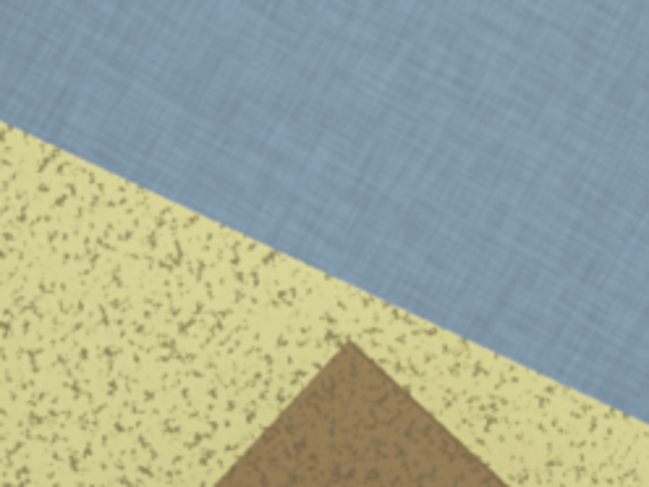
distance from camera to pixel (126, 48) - 32 cm.
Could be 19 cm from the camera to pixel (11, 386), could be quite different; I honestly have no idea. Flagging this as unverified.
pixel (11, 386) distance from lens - 31 cm.
